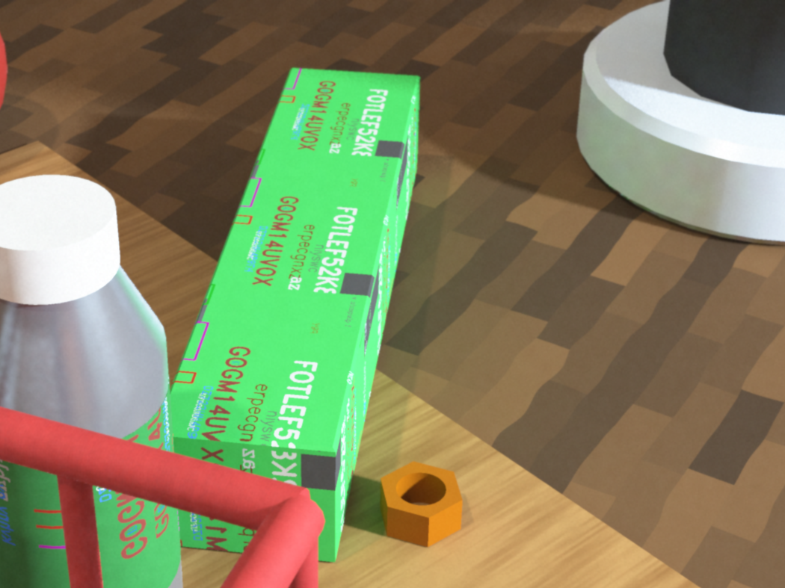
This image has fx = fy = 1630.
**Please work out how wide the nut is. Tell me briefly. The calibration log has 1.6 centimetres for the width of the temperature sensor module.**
The nut: about 2.1 centimetres.

